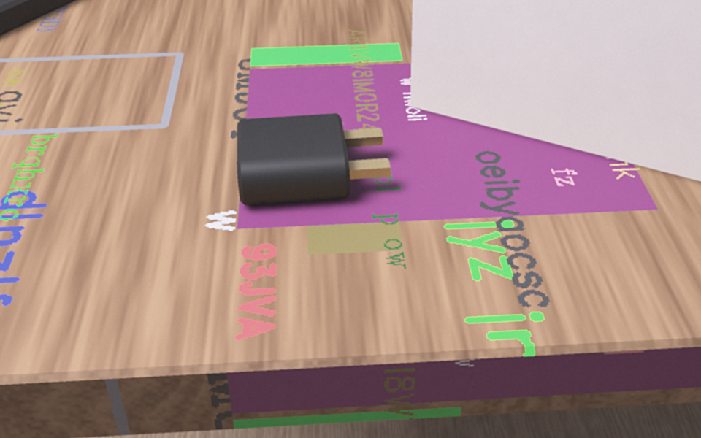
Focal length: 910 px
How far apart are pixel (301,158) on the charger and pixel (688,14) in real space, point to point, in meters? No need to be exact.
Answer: Approx. 0.14 m.
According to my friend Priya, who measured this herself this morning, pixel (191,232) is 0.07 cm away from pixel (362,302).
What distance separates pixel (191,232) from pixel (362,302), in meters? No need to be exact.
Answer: 0.07 cm can't be right. It looks like about 0.07 m.
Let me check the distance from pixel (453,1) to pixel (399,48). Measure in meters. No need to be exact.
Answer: Approx. 0.09 m.
